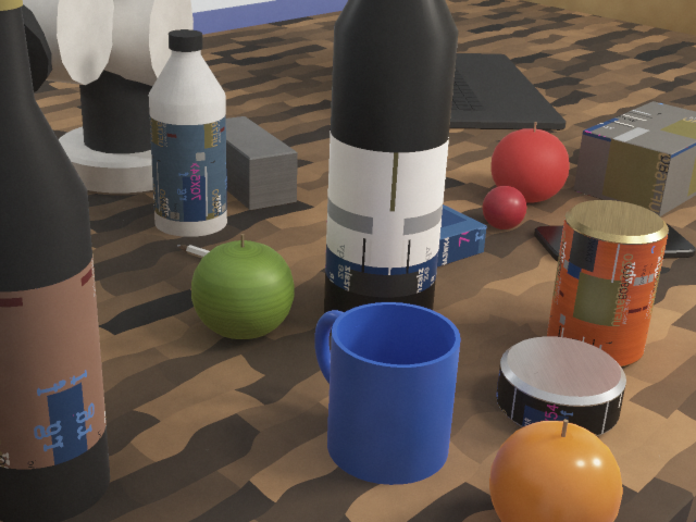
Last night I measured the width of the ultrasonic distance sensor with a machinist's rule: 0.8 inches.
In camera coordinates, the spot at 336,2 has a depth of 261.2 inches.
